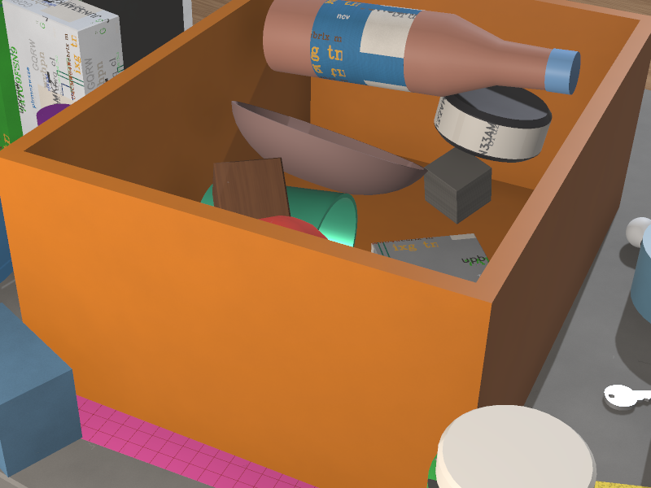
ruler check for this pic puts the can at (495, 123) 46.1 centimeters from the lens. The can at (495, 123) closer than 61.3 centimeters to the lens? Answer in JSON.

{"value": true}

